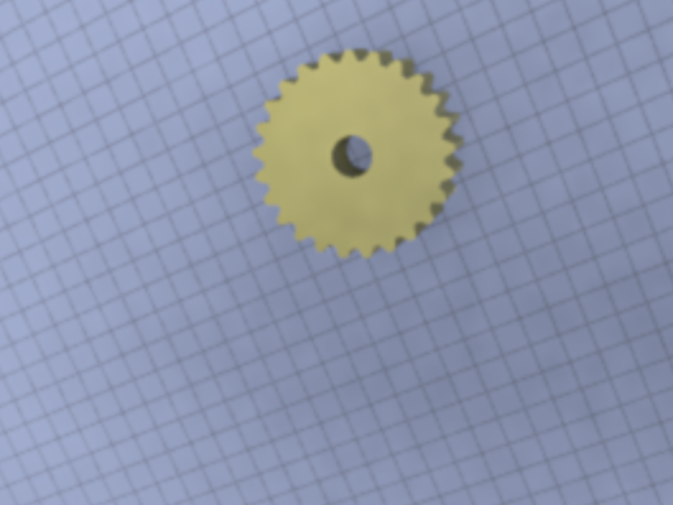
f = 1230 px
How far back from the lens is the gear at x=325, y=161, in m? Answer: 0.341 metres
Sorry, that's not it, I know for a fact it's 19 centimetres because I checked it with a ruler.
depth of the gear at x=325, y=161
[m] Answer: 0.19 metres
